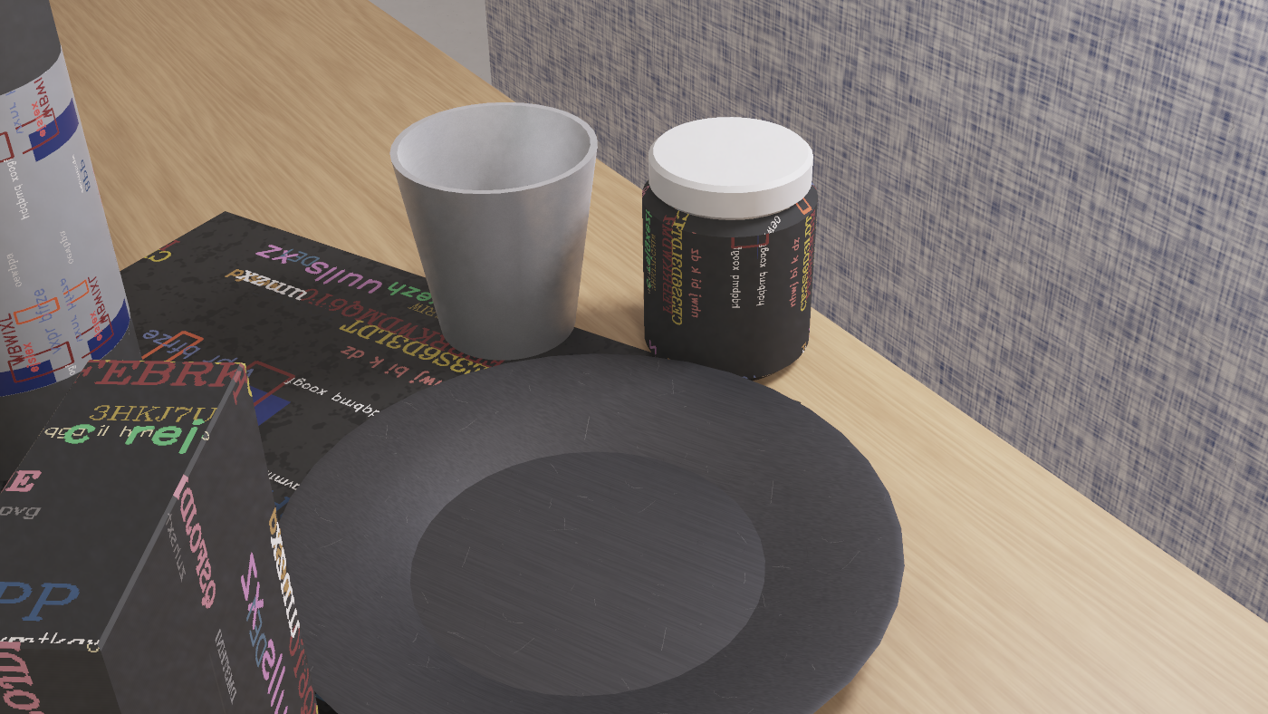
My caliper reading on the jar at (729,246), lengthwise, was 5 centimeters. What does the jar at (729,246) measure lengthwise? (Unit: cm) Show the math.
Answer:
True size ≈ 5.0 cm (as stated)
There's nothing to calculate: the length is 5.0 cm.
